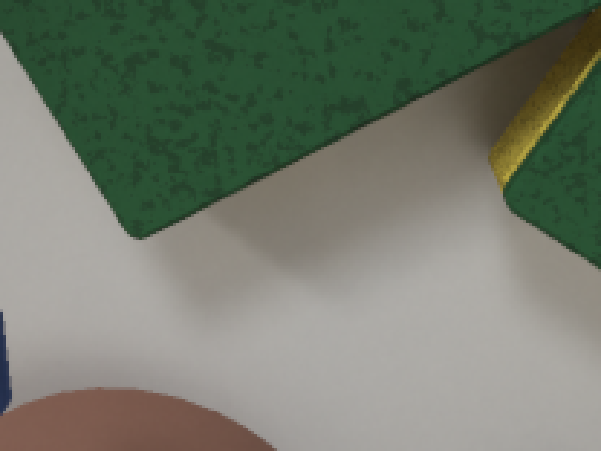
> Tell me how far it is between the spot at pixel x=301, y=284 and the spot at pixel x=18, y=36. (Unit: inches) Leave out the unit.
3
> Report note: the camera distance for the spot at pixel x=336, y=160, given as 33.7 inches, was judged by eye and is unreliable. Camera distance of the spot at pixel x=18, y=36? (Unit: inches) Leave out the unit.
5.8
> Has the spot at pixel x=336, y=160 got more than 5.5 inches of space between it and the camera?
yes
